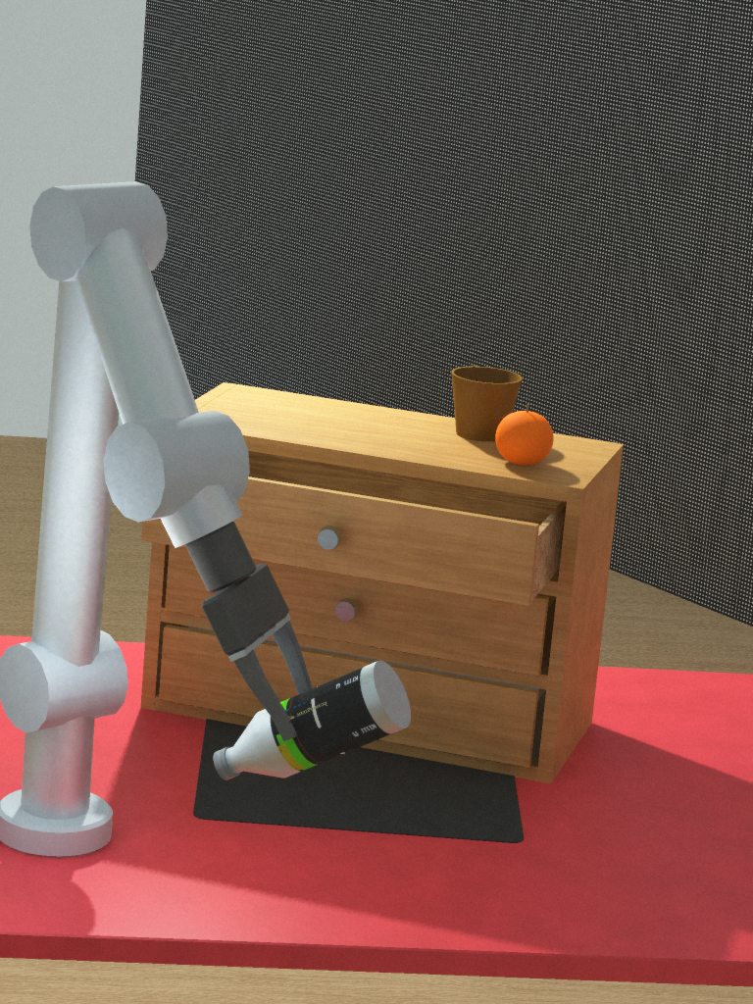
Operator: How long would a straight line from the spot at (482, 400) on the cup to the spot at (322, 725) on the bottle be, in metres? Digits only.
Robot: 0.81
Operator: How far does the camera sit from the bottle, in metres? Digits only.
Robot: 2.72
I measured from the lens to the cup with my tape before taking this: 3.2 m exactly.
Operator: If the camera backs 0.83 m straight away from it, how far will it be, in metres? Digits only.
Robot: 4.03
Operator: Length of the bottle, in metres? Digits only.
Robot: 0.19
